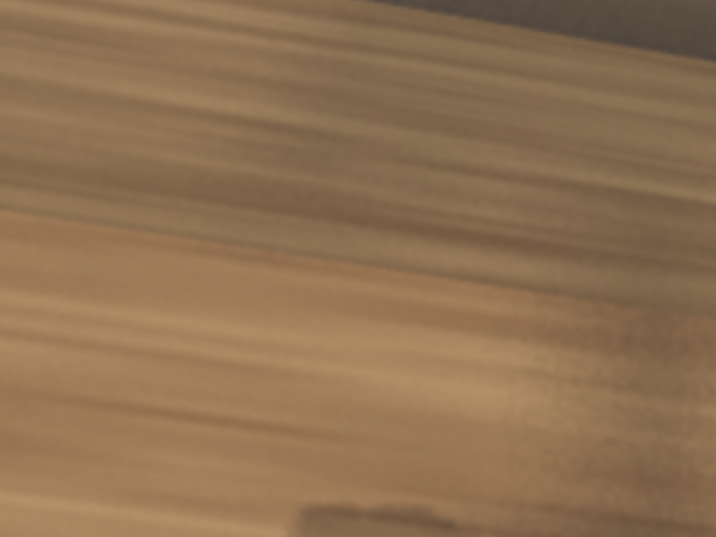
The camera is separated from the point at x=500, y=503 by 120 mm.
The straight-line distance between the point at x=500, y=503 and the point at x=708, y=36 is 72 mm.
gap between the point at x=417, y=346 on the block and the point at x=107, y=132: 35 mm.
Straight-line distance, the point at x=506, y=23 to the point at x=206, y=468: 72 mm.
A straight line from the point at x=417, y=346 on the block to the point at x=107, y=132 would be 35 mm long.
